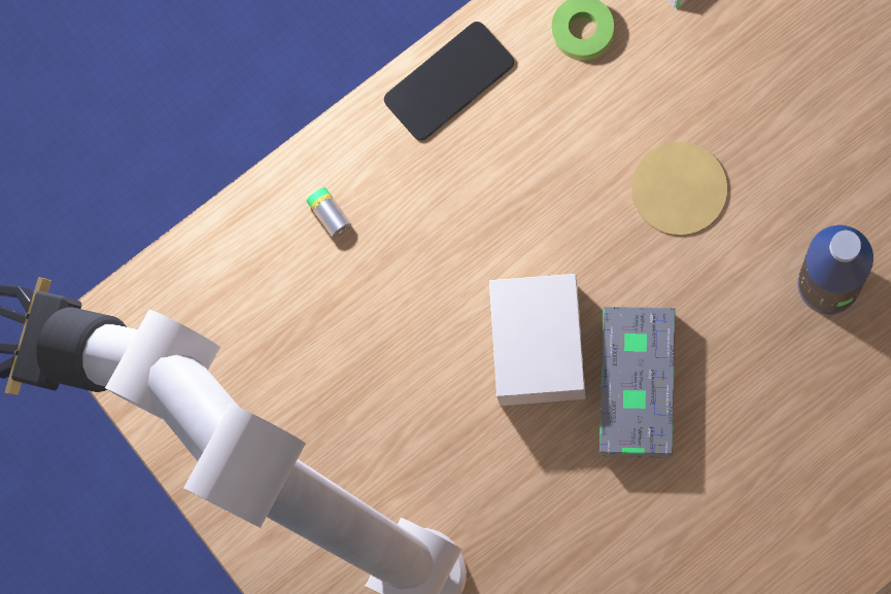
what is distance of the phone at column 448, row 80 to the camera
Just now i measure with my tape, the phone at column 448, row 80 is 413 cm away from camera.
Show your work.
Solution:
Depth ≈ 413.0 cm (given)
Answer: 413.0 cm
